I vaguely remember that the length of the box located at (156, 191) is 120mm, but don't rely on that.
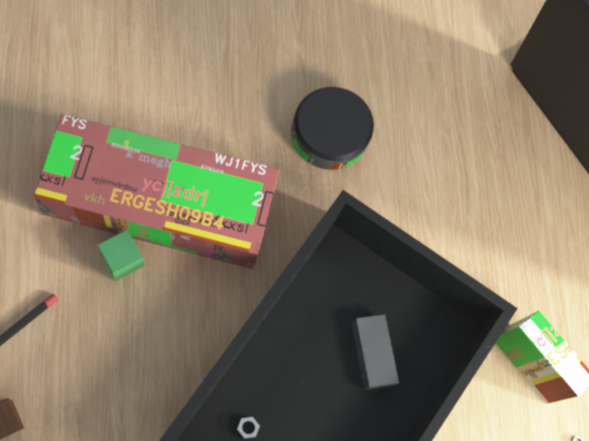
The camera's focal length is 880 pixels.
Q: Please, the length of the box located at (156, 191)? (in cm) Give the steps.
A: Distance from the camera ≈ 88.0 cm
Endpoints: (45, 162), (265, 219)
Apparent size = sqrt((265 - 45)^2 + (219 - 162)^2) = 227 px
Physical size = distance from the camera * apparent size / focal length = 88.0 * 227 / 880 = 22.7 cm
